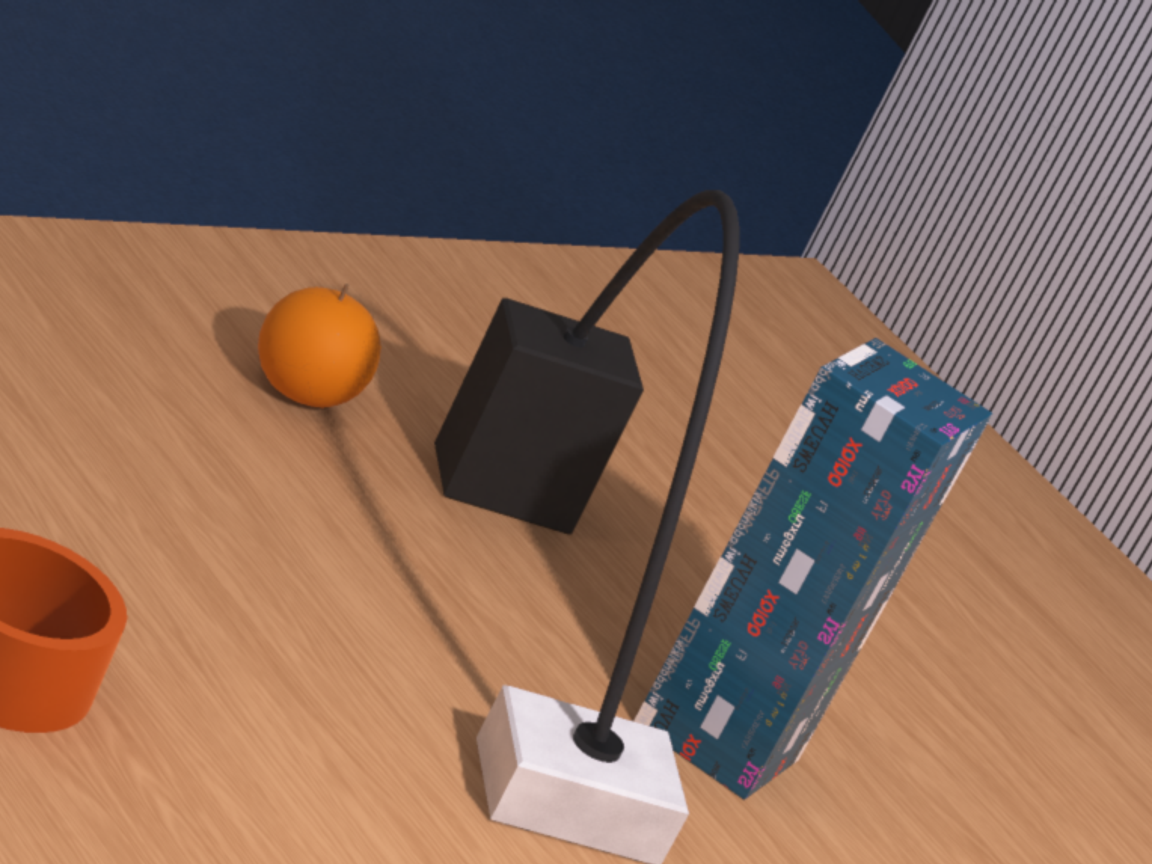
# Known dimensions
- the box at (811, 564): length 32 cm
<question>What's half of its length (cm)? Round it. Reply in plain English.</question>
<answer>That comes to 16 cm.</answer>
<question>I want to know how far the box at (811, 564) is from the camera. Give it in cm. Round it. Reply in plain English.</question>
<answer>246 cm from the camera.</answer>
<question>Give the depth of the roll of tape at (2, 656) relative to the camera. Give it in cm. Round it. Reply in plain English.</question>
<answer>It's 224 cm away.</answer>
